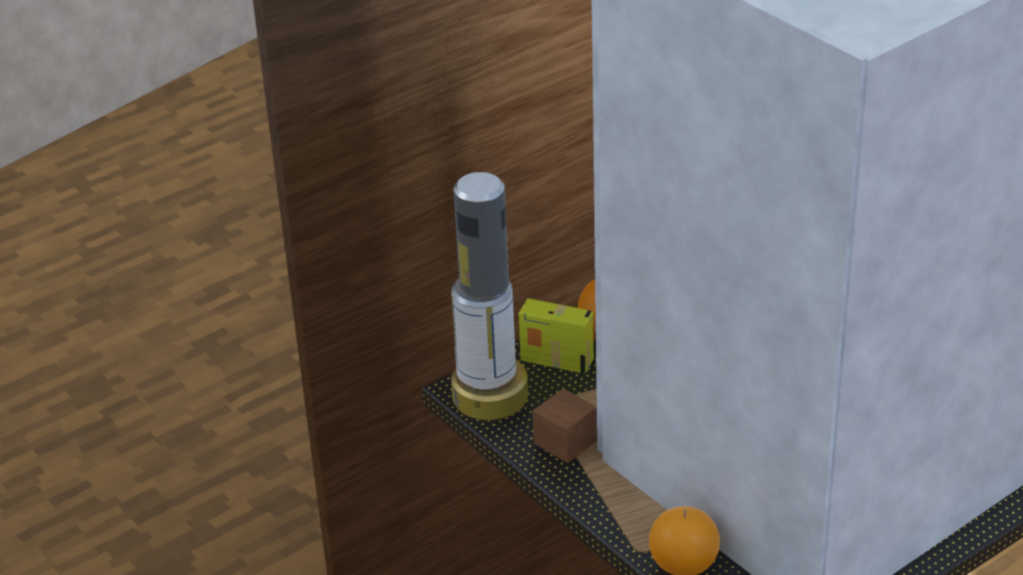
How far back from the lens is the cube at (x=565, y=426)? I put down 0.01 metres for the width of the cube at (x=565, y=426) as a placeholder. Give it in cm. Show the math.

Real size ≈ 7.5 cm
Edges: (536, 408), (594, 442)
Size in pixels = √((594 - 536)² + (442 - 408)²) = 67 px
Focal length ≈ 1950 px
Distance = focal length × real size / size in pixels = 1950 × 7.5 / 67 = 218.3 cm
